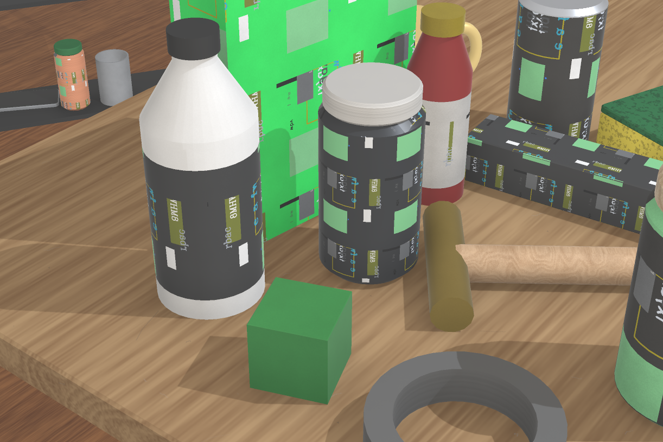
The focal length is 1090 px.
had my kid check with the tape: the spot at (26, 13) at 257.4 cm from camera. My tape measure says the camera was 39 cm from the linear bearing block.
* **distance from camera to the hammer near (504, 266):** 52.5 cm
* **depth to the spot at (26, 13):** 257.4 cm
